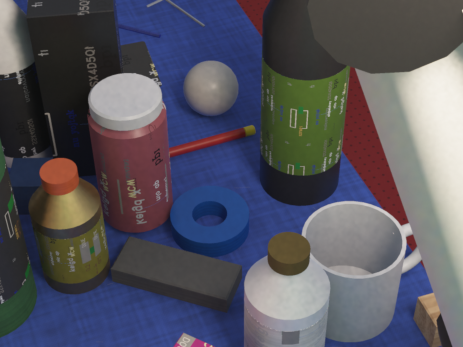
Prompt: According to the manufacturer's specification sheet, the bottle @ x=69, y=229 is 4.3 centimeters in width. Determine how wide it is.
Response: 4.3 centimeters

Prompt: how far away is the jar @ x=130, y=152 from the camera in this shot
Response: 58.6 centimeters

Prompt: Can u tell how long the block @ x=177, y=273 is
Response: 8.1 centimeters

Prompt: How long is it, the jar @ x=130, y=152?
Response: 11 centimeters

